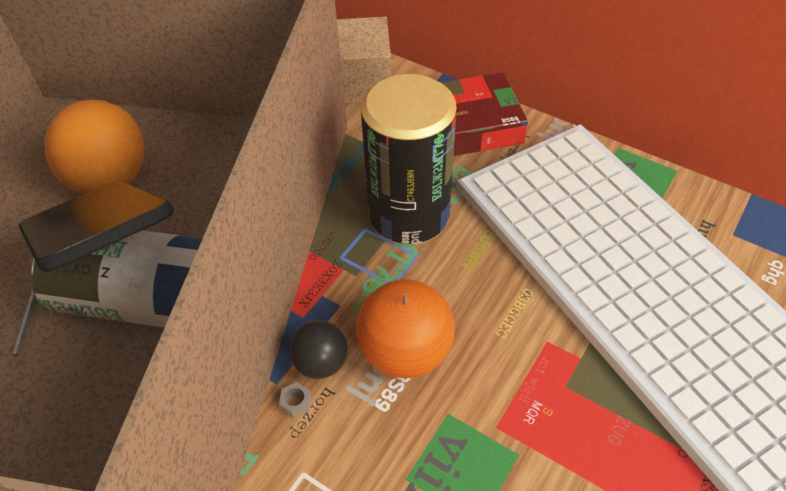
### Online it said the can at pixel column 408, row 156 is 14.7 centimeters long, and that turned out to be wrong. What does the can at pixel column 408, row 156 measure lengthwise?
13.1 centimeters.

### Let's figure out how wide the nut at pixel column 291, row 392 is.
2.2 centimeters.

